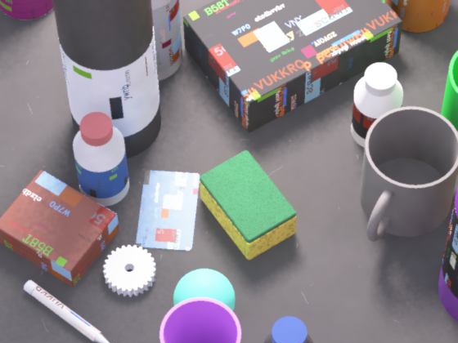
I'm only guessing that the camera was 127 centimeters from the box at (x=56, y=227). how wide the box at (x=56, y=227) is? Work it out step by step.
Distance from the camera ≈ 163.9 cm
Opposite edges: (14, 201), (99, 253)
Apparent size = √((99 - 14)² + (253 - 201)²) = 100 px
Focal length ≈ 1720 px
Real size = distance from the camera · apparent size / focal length = 163.9 · 100 / 1720 = 9.5 cm
